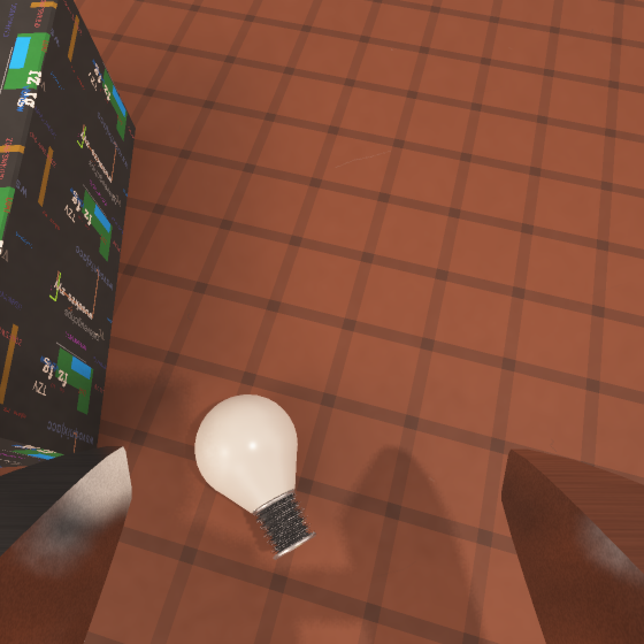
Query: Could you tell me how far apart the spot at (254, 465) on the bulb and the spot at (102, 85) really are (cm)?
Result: Approx. 14.8 cm
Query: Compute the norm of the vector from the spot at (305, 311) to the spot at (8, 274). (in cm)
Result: Approx. 9.3 cm
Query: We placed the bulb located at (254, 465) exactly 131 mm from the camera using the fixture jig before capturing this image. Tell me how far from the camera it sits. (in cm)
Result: 13.1 cm
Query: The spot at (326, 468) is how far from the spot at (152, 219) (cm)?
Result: Approx. 11.7 cm
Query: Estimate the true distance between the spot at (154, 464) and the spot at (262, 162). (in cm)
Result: Approx. 12.4 cm
